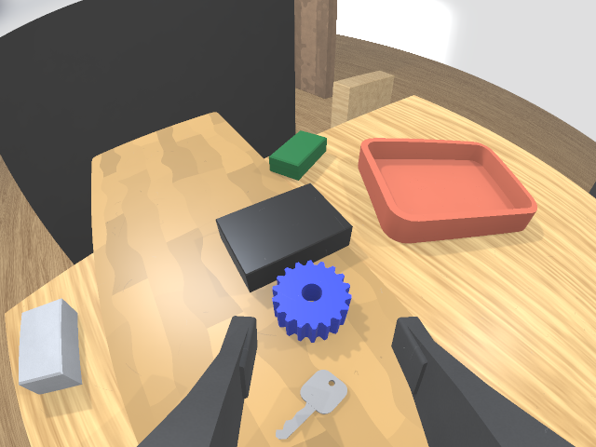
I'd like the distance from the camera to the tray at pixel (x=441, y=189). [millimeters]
About 281 mm.
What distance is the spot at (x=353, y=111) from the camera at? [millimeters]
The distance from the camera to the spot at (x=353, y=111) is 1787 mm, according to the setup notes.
I'll go with the given 1787 mm.
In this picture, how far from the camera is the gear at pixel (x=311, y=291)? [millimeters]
The camera is 190 mm from the gear at pixel (x=311, y=291).
